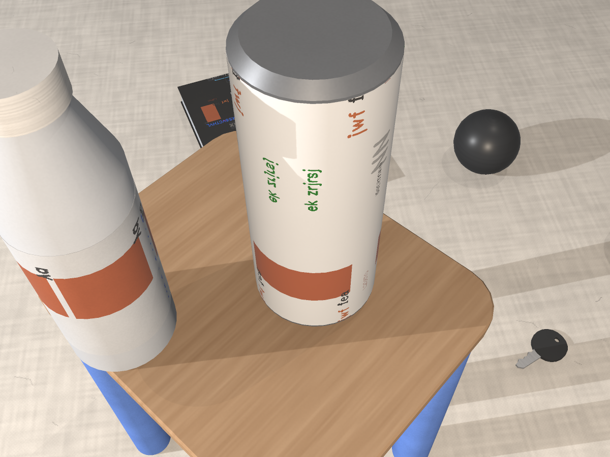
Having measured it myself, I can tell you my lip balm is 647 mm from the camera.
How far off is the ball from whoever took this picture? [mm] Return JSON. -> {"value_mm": 562}
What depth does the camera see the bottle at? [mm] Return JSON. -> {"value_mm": 196}
